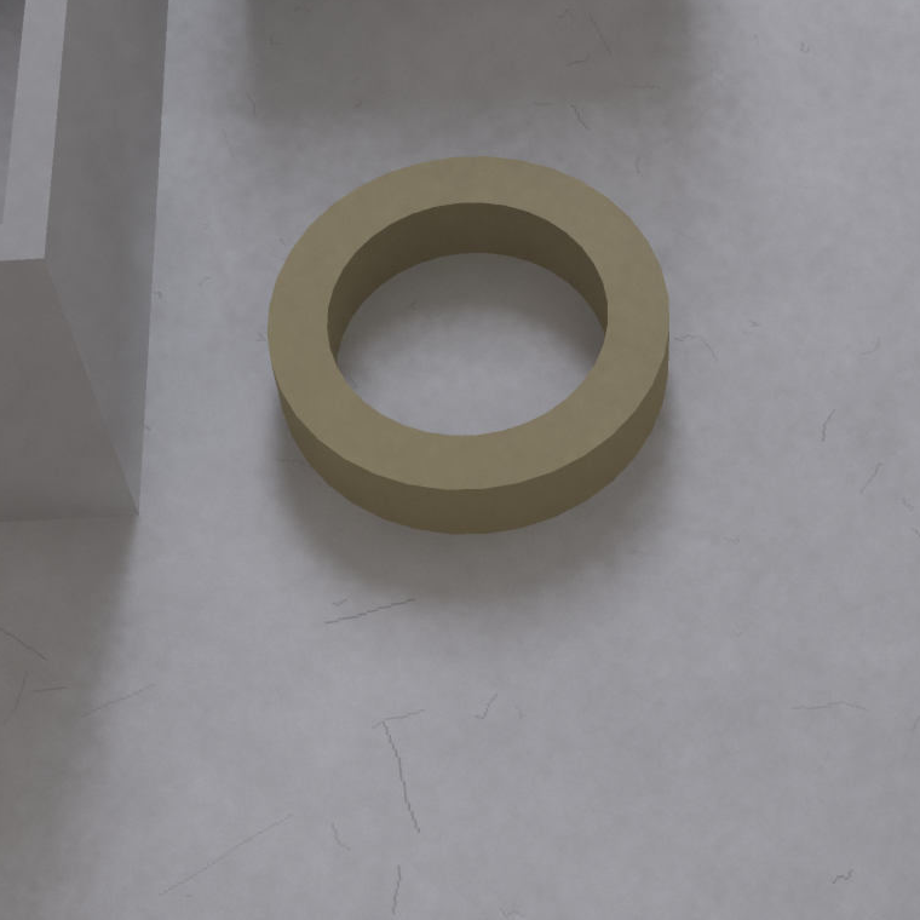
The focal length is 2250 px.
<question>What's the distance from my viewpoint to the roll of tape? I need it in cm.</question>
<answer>58.3</answer>
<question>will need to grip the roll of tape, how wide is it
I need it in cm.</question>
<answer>10.7</answer>
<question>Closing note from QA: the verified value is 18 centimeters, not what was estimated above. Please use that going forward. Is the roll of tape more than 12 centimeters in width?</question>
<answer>Yes.</answer>
